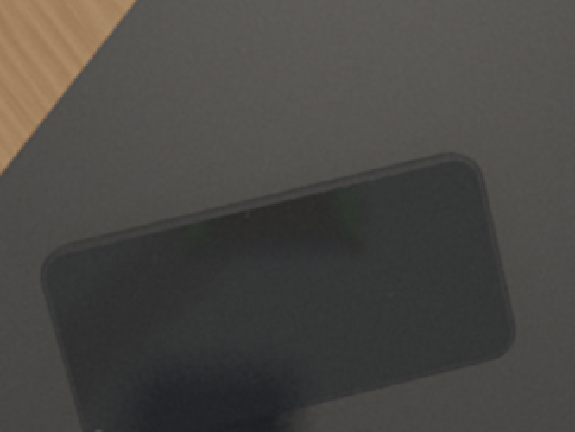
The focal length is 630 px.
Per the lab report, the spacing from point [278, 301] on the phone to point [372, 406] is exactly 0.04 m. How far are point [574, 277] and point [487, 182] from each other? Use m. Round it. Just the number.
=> 0.03
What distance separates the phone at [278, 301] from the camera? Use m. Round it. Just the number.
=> 0.16
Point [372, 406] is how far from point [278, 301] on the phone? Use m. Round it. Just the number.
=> 0.04
